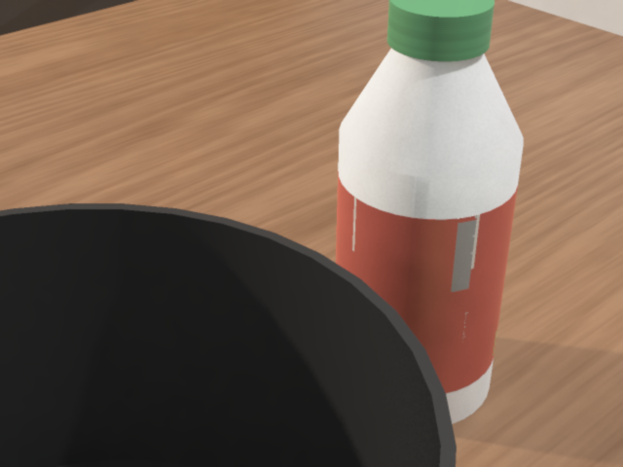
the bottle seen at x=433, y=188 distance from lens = 27.8 centimetres
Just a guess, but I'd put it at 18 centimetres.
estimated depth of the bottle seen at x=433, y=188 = 27.8 centimetres
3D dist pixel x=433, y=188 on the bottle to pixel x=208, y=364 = 8.3 centimetres
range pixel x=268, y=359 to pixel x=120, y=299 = 4.6 centimetres
